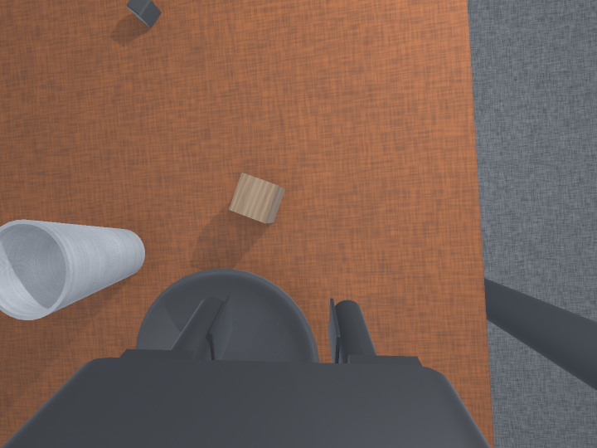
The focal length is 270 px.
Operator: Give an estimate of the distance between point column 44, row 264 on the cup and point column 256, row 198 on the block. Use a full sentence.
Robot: The vector from point column 44, row 264 on the cup to point column 256, row 198 on the block has a length of 191 mm.
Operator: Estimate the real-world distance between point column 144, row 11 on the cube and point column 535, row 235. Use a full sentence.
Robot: Between point column 144, row 11 on the cube and point column 535, row 235, the distance is 1313 mm.
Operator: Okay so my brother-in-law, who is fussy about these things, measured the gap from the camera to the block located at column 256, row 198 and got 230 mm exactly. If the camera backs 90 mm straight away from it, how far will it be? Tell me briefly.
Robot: That would be 320 mm.
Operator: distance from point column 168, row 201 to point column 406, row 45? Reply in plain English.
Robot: Straight-line distance, point column 168, row 201 to point column 406, row 45: 272 mm.
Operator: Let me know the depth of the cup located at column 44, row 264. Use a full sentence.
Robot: The distance from the camera to the cup located at column 44, row 264 is 231 mm.
